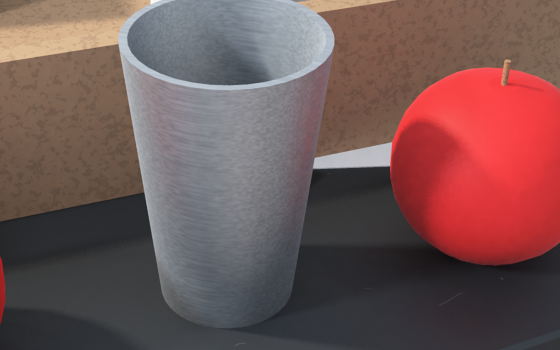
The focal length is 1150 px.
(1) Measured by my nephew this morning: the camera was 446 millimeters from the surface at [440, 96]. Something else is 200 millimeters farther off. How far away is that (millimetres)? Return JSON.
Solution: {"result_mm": 646}
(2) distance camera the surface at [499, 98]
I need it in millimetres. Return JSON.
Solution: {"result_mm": 436}
